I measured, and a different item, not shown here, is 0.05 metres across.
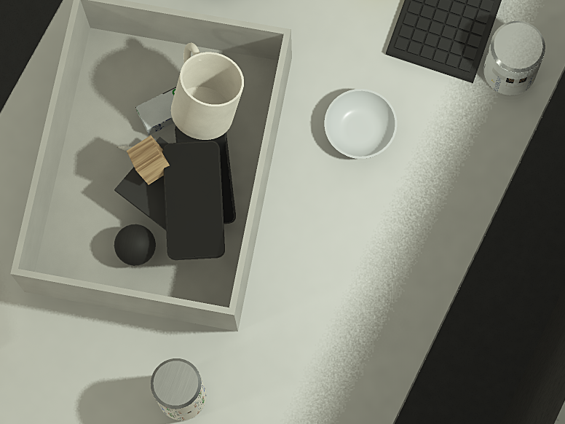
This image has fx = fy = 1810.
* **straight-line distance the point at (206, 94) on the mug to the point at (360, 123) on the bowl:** 0.22 metres.
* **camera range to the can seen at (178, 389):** 2.34 metres.
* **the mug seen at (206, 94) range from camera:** 2.5 metres.
